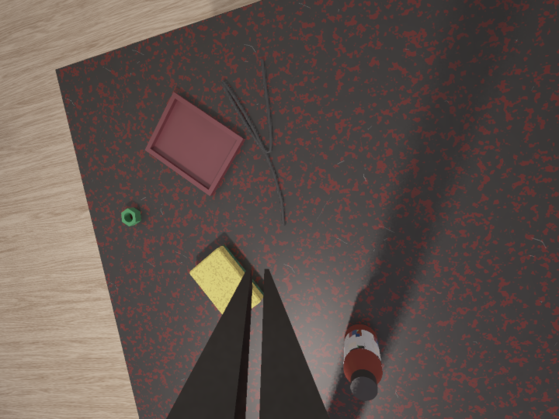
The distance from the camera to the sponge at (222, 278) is 449 mm.
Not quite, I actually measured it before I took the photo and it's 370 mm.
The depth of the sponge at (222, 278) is 370 mm.
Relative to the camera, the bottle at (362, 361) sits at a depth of 296 mm.
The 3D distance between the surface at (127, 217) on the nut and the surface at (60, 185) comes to 1073 mm.
